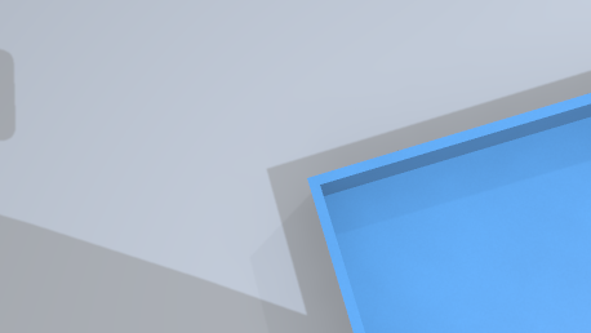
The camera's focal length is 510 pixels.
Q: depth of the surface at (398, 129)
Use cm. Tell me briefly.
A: I'd estimate 19.5 cm.
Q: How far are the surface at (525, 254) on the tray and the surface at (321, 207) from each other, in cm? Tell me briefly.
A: Somewhere around 7.2 cm.
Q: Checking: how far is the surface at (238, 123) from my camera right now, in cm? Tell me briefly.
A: 20.2 cm, roughly.
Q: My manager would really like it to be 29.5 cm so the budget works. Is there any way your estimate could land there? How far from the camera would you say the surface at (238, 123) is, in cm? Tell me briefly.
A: 20.2 cm.
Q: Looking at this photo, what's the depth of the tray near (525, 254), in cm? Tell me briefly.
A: About 17.6 cm from the camera.
